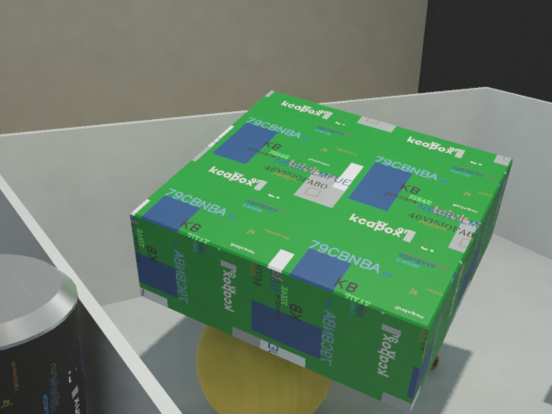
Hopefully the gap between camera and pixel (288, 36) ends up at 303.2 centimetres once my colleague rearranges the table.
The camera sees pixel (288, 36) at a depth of 351.8 centimetres.
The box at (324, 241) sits 28.3 centimetres from the camera.
